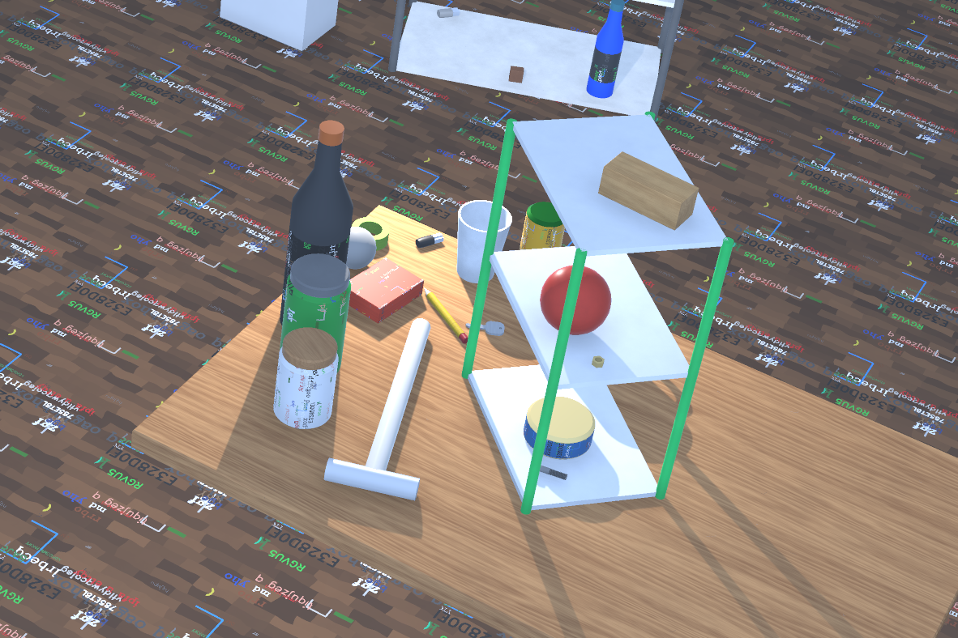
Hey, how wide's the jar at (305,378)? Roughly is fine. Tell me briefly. In reality, the jar at (305,378) is 7 cm wide.
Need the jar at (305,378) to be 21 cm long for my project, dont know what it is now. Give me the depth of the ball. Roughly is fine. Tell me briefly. The distance from the camera to the ball is 278 cm.
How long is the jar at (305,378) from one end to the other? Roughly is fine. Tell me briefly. Along its longest axis, the jar at (305,378) measures 12 cm.
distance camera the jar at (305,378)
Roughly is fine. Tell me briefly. The jar at (305,378) sits 250 cm from the camera.
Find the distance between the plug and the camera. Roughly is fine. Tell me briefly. The camera sees the plug at a depth of 288 cm.
